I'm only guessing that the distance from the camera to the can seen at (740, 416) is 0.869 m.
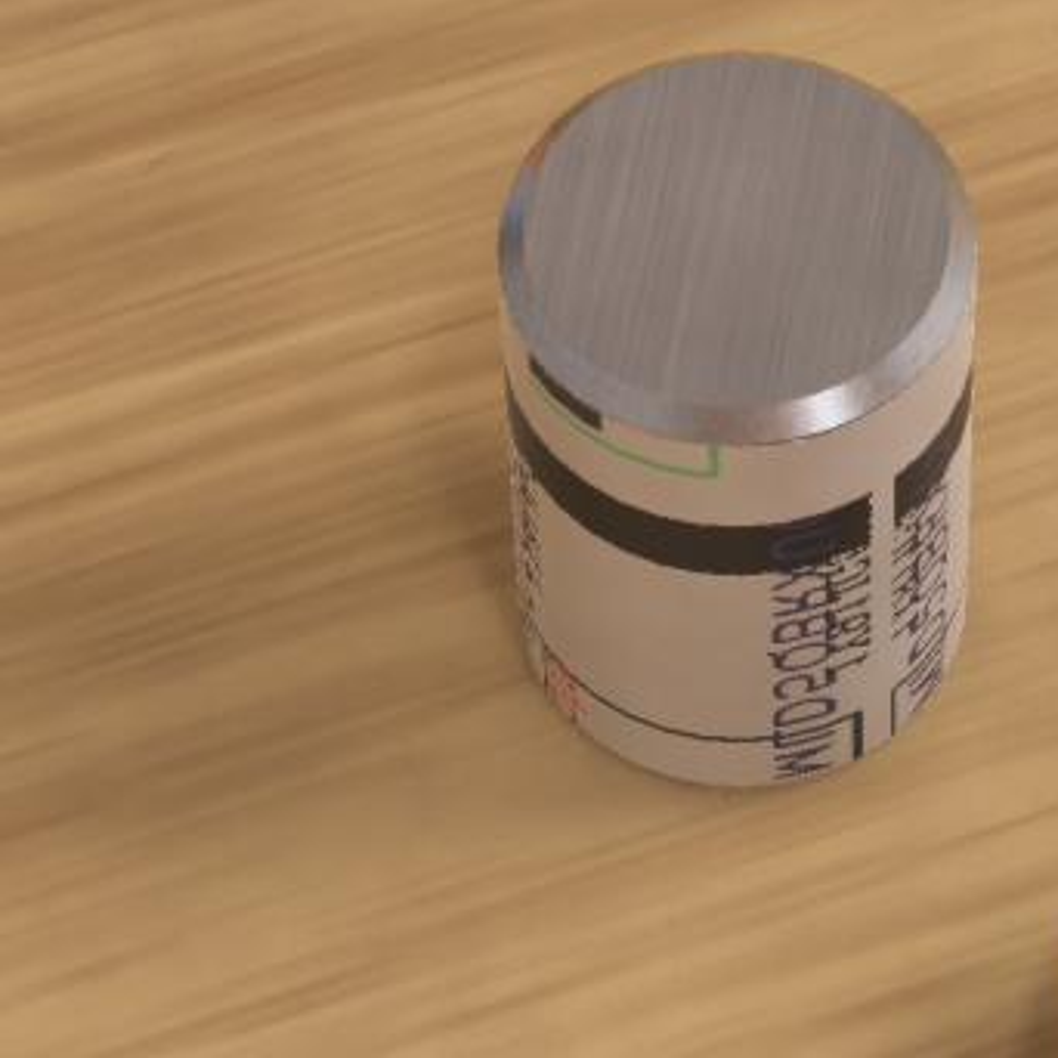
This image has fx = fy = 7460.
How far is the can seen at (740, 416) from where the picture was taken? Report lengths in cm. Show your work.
Physical size ≈ 7.3 cm
Opposite edges: (507, 434), (971, 404)
Size in the image = √((971 - 507)² + (434 - 404)²) = 465 px
Depth = focal length × physical size / size in the image = 7460 × 7.3 / 465 = 117.1 cm
